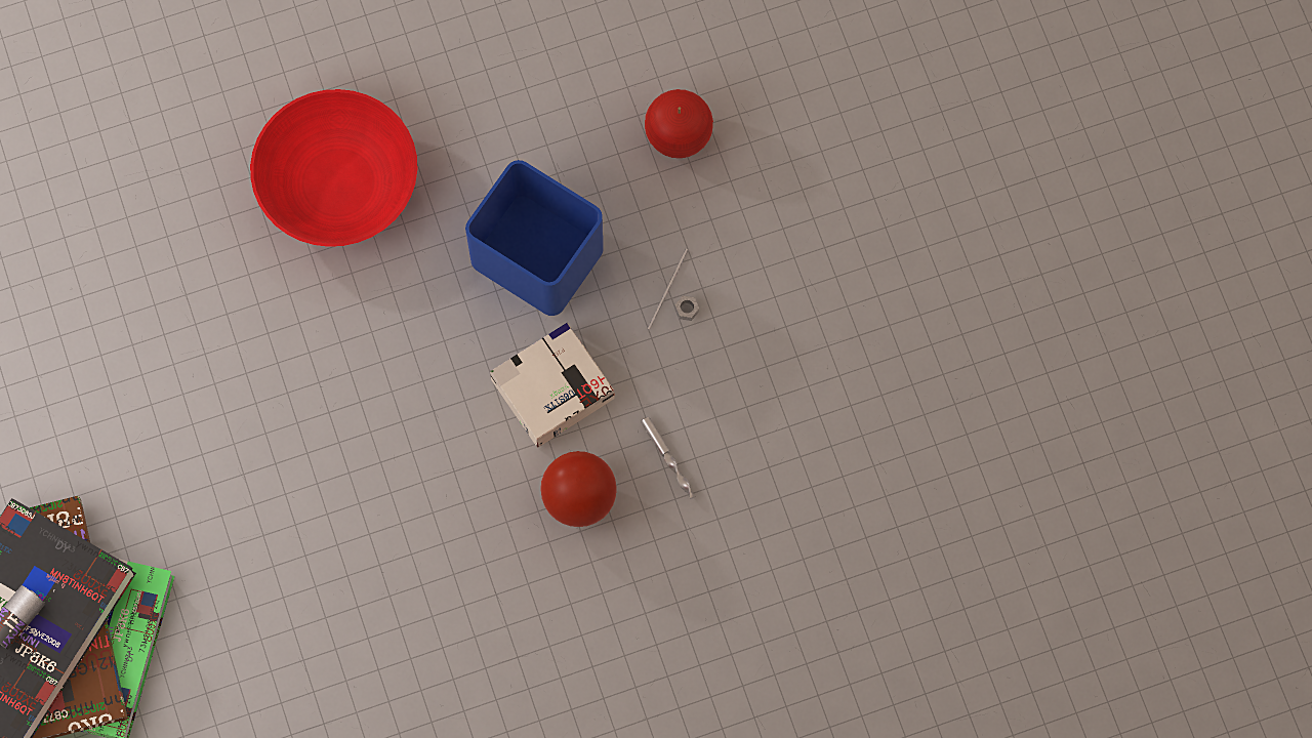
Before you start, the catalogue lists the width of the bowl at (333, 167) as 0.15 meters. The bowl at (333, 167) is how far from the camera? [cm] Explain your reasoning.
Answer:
True size = 15.0 cm (given)
Edges: (250, 168), (416, 168)
Size in the image = 416 - 250 = 166 px
Focal length ~ 2960 px
Depth = focal length * true size / size in the image = 2960 * 15.0 / 166 = 267.5 cm
